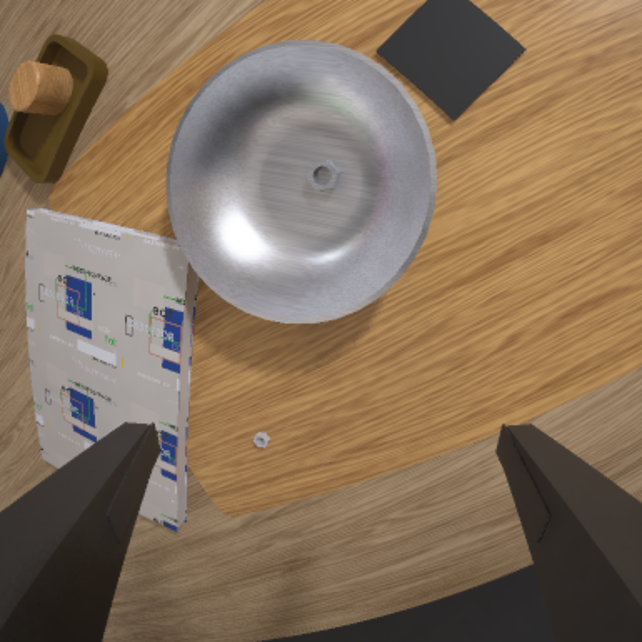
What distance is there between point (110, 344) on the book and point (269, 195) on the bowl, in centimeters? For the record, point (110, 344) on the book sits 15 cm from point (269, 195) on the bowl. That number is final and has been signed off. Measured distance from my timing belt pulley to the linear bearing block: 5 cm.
15 cm

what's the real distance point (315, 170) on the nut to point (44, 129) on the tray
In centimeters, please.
22 cm

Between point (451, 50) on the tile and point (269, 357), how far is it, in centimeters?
19.9 cm

